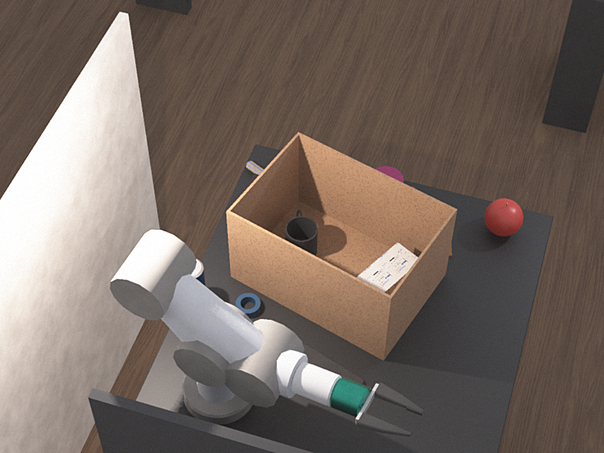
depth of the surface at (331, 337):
2.3 metres
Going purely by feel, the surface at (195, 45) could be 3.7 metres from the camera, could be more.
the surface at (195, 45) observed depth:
3.8 metres
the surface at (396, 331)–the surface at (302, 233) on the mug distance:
0.3 metres
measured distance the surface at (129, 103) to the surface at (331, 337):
0.7 metres
